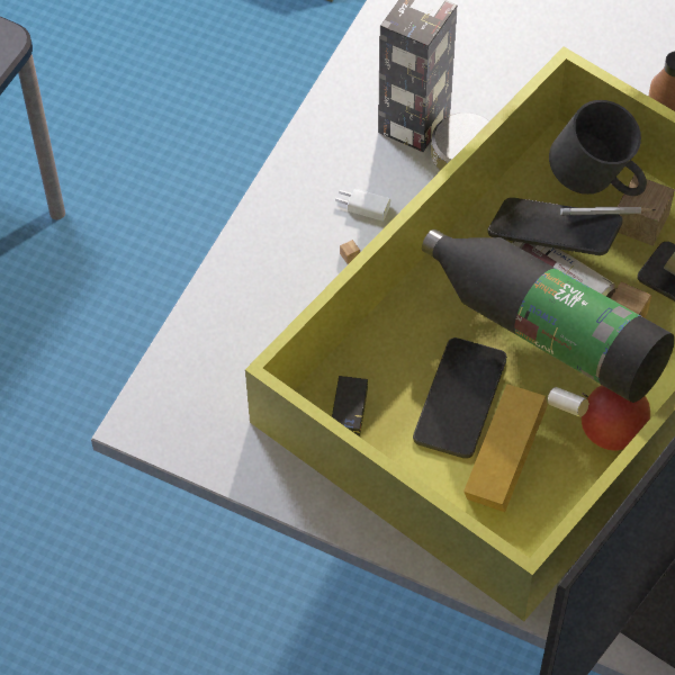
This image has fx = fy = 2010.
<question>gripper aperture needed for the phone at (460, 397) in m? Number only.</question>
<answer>0.07</answer>
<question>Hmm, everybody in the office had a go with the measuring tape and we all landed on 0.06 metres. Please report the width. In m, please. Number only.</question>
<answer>0.06</answer>
